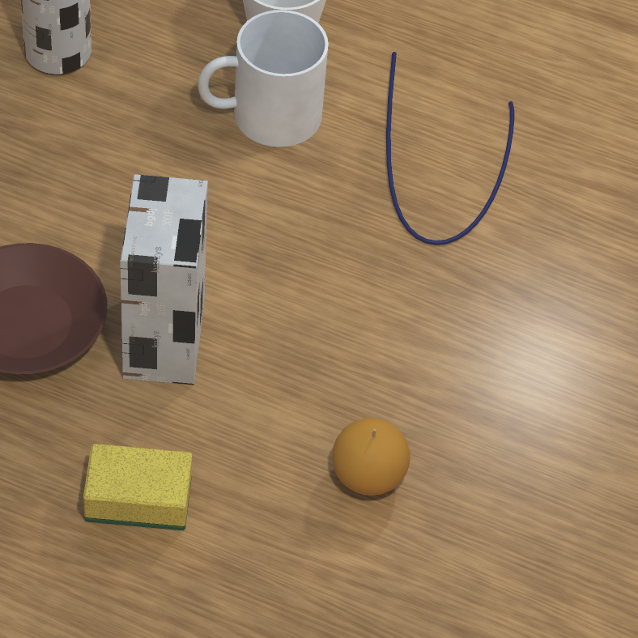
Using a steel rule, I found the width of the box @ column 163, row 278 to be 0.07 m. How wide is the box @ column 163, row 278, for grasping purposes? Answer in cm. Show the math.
Actual size = 7.0 cm, as given
So the width is 7.0 cm.
